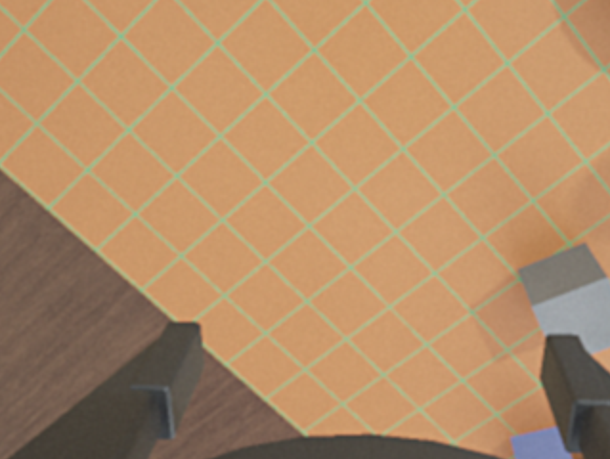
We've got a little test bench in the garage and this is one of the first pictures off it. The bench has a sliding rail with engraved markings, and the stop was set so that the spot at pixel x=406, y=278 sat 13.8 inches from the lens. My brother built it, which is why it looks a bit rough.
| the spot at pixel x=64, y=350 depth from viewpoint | 66.3 inches |
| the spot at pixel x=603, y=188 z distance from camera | 12.4 inches |
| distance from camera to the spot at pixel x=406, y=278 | 13.8 inches |
